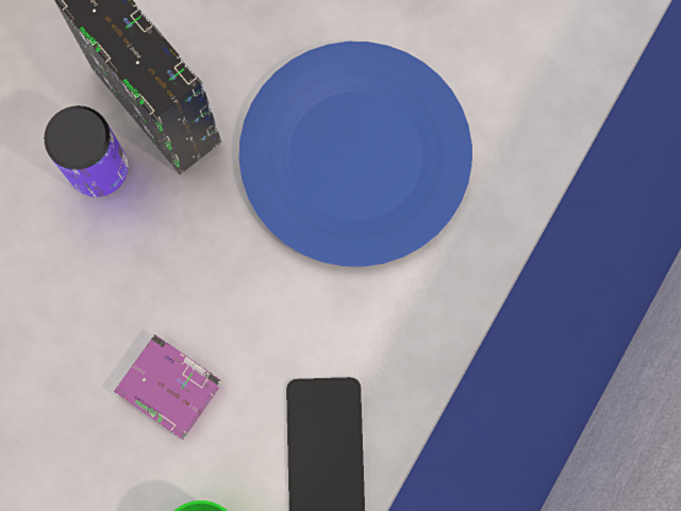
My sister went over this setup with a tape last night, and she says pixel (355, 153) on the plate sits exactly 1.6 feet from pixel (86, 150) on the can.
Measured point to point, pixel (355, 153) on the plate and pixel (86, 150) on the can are 1.6 feet apart.
